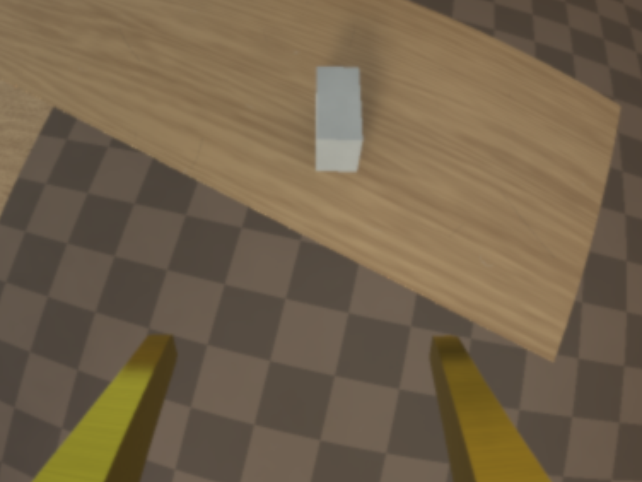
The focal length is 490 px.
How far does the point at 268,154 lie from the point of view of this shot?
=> 33.4 cm.
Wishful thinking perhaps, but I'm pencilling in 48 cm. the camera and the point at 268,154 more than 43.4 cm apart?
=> No.
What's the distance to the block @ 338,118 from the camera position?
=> 30 cm.
